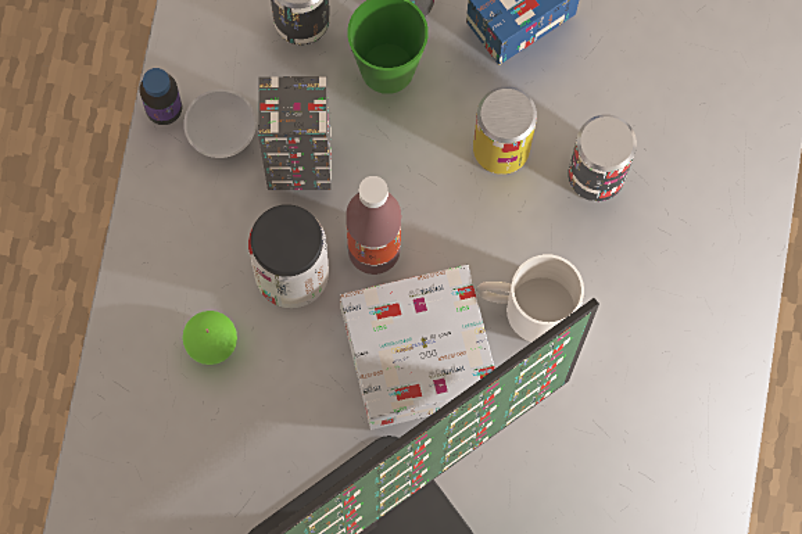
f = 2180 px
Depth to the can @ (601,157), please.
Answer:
2.39 metres
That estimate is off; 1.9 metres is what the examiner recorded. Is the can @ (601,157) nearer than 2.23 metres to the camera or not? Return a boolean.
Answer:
true
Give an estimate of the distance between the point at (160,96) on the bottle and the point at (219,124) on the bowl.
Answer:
0.08 metres
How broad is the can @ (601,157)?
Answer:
0.05 metres
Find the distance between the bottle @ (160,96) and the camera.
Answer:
1.95 metres
